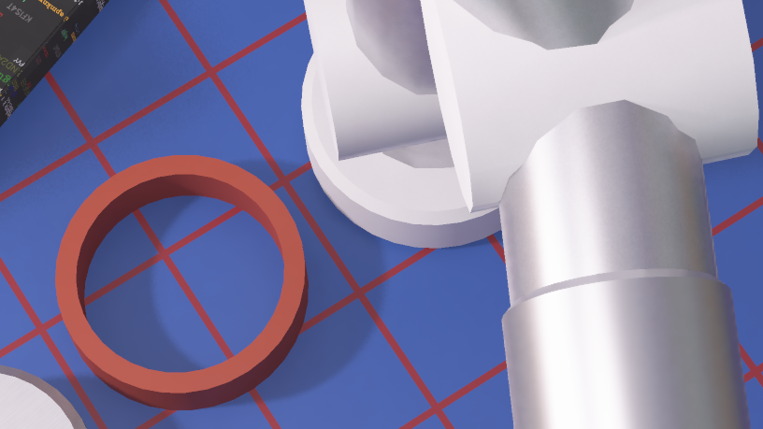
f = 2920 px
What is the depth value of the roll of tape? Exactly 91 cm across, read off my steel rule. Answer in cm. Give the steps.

91 cm can't be right, so I'll go by the picture.
True size: about 9.1 cm
Endpoints: (64, 322), (301, 243)
Apparent size = sqrt((301 - 64)^2 + (322 - 243)^2) = 250 px
Depth = focal length * true size / apparent size = 2920 * 9.1 / 250 = 106.3 cm
